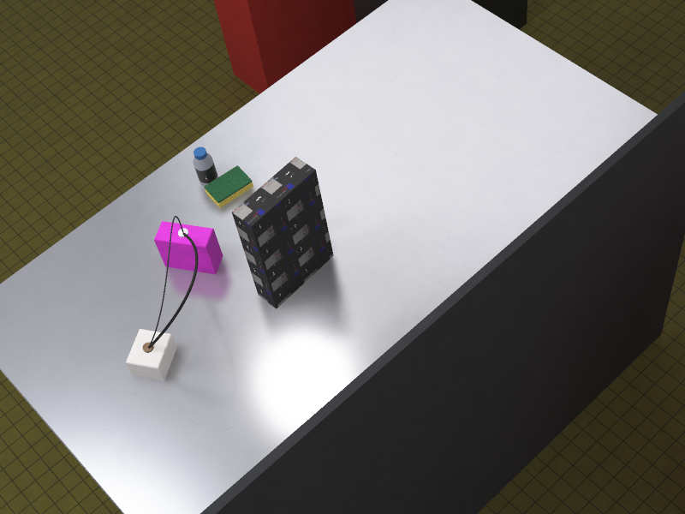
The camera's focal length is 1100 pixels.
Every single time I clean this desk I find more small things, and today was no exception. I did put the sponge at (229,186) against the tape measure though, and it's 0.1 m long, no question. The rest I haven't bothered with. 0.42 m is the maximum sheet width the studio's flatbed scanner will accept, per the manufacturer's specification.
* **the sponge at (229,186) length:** 0.1 m
